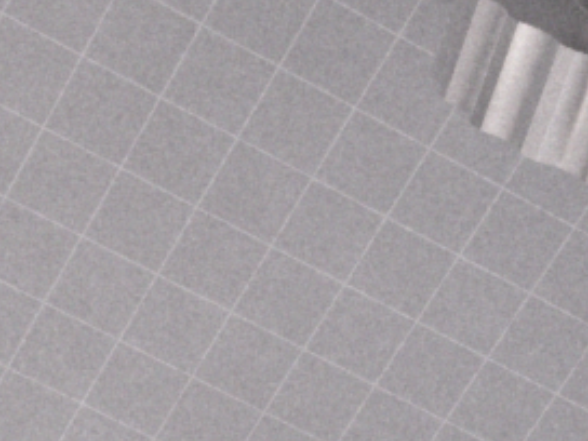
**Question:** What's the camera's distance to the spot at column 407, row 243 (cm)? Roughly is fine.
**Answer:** 24 cm

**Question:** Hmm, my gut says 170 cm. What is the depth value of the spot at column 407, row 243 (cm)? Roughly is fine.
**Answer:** 24 cm

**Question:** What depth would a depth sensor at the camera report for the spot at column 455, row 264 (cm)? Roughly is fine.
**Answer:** 24 cm

